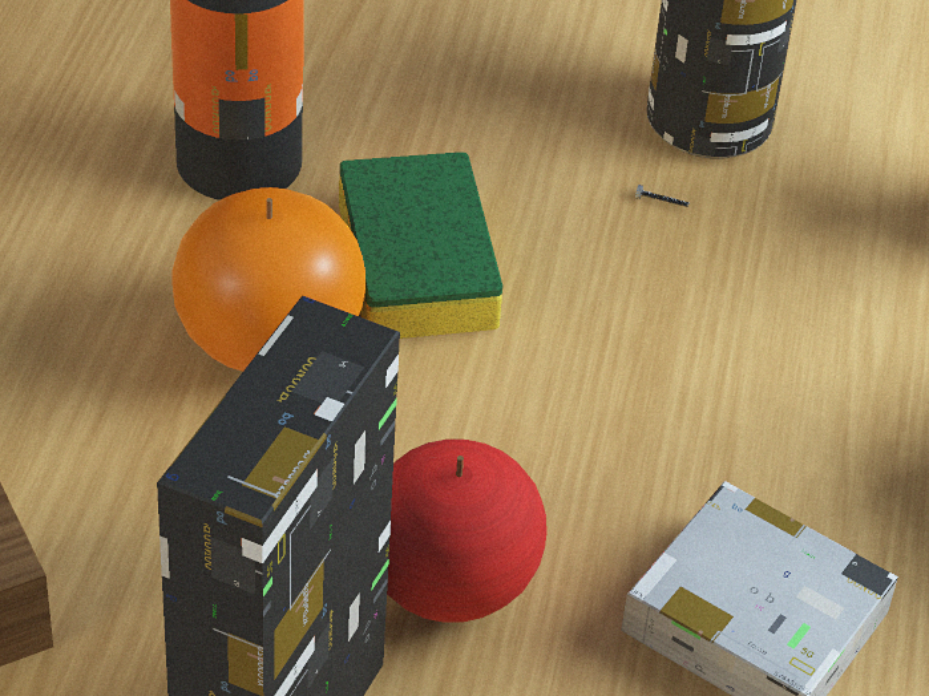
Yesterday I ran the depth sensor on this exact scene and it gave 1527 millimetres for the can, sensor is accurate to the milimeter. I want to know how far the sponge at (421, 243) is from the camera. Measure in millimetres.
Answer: 1458
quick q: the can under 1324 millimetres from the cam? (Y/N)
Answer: N
